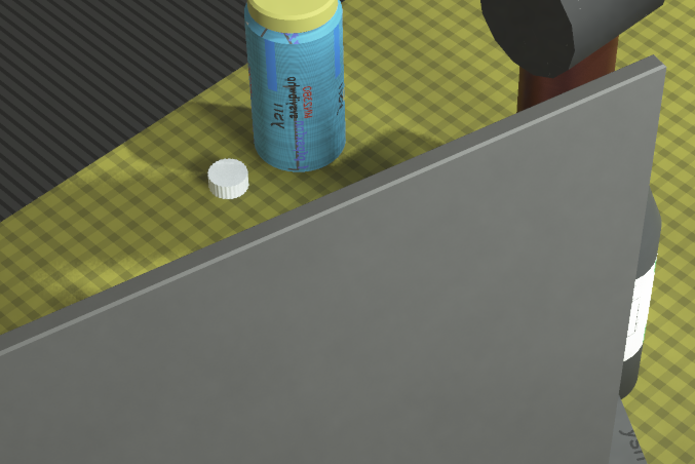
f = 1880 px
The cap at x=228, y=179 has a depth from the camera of 129.7cm.
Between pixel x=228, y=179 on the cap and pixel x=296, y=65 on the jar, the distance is 10.6cm.
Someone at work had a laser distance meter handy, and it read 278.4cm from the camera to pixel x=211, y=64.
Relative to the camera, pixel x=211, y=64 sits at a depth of 278.4cm.
